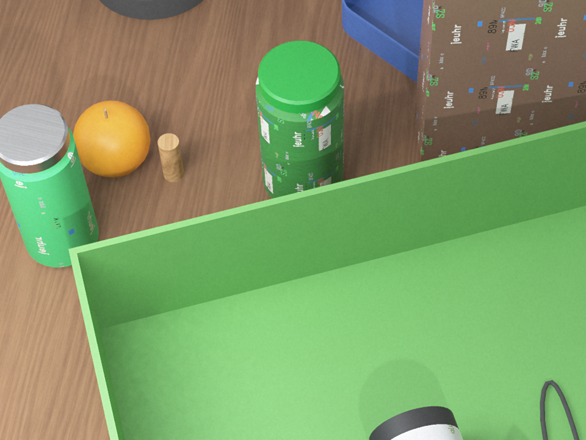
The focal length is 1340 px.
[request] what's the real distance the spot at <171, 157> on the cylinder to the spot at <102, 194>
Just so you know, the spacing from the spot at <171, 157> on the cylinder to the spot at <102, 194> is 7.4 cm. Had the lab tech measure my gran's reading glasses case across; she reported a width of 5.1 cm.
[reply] 7.4 cm
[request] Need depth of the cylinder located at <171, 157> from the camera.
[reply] About 114.3 cm
